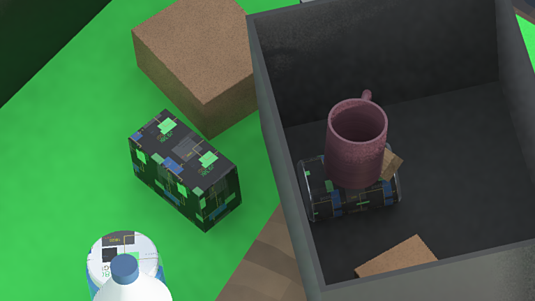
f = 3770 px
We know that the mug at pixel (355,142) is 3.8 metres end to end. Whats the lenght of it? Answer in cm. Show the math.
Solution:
3.8 metres can't be right, so I'll go by the picture.
Depth ≈ 430.1 cm
Edges: (350, 189), (360, 98)
Size in the image = √((360 − 350)² + (189 − 98)²) = 92 px
Real size = depth × size in the image ÷ focal length = 430.1 × 92 ÷ 3770 = 10.5 cm
